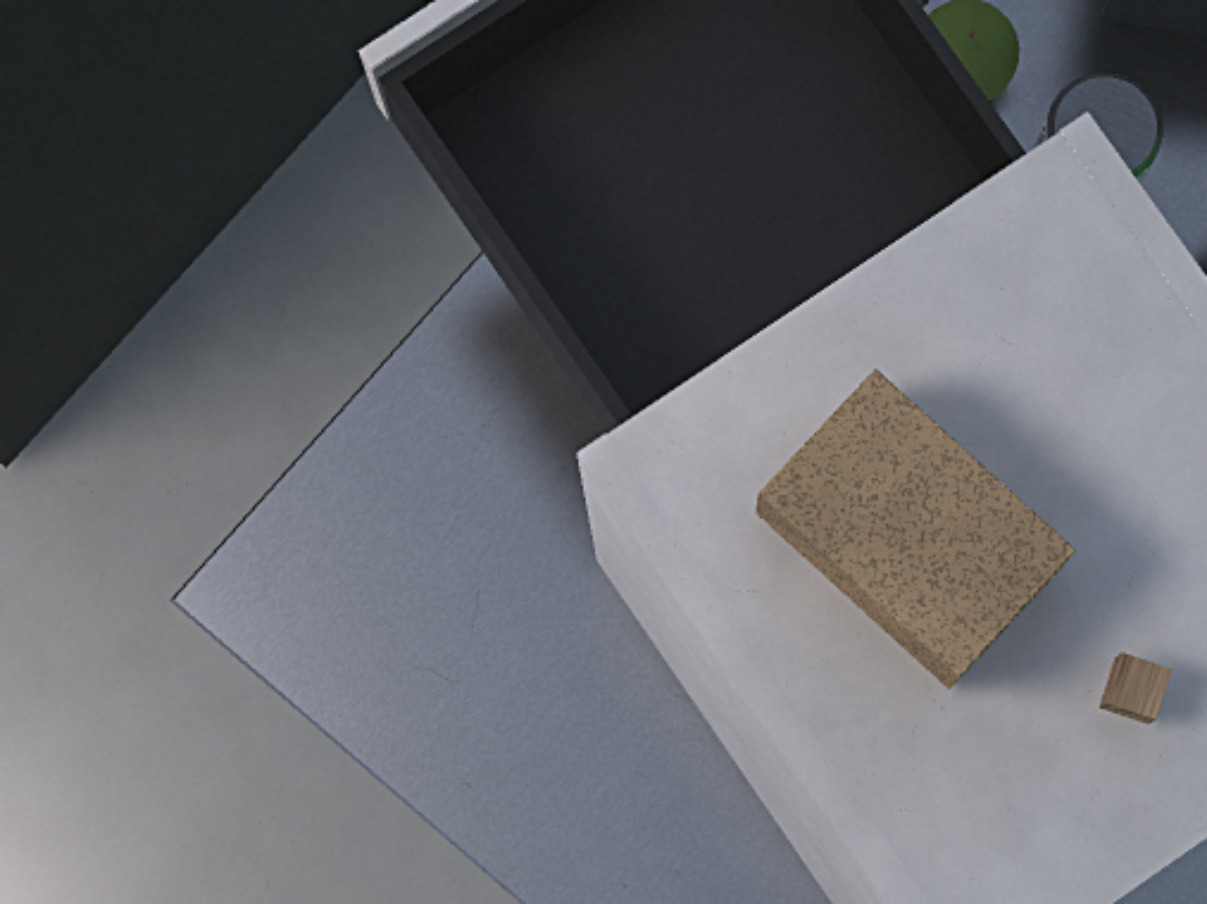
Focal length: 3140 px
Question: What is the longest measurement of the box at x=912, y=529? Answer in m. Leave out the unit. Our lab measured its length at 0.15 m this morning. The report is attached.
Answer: 0.15

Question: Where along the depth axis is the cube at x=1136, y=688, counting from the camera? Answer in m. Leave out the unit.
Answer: 1.77

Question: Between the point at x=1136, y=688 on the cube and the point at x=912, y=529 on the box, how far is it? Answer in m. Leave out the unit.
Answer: 0.16

